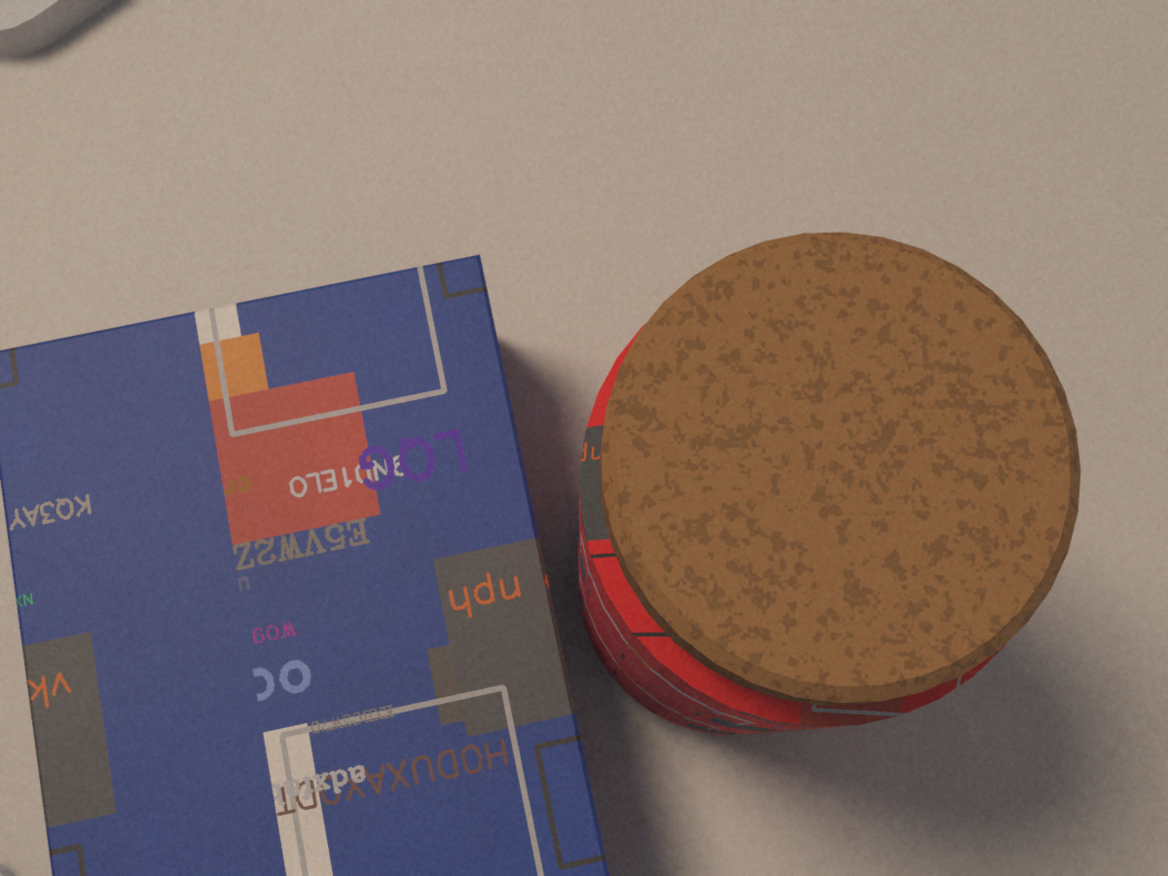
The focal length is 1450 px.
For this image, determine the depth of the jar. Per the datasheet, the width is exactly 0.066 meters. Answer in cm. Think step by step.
Real span ~ 6.6 cm (given)
Edges: (579, 483), (1079, 483)
Span in the image = 1079 - 579 = 500 px
Depth = focal length * real span / span in the image = 1450 * 6.6 / 500 = 19.1 cm
